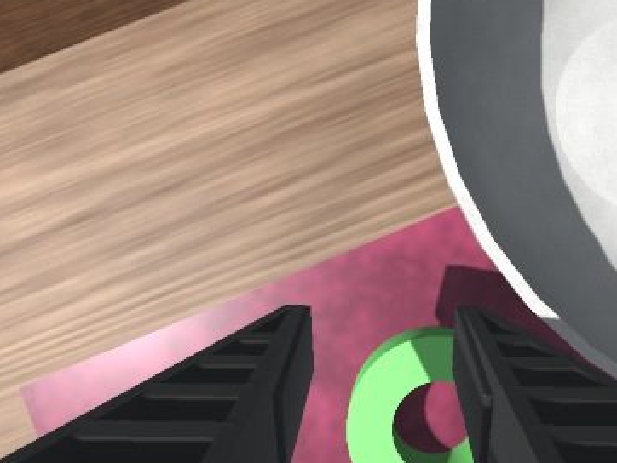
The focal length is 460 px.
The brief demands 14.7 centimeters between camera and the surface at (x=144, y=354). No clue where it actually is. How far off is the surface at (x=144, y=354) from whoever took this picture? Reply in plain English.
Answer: That's 18.5 centimeters.
